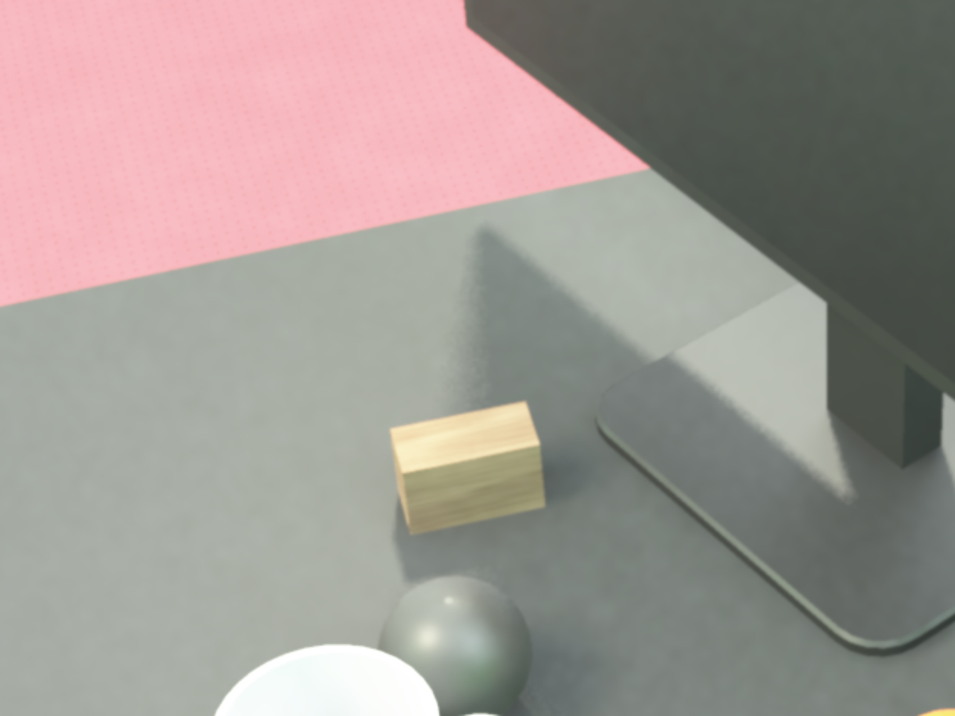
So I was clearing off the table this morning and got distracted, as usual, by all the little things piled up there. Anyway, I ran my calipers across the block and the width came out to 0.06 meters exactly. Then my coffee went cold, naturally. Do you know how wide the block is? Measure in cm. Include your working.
Real size = 6.0 cm (given)
Answer: 6.0 cm
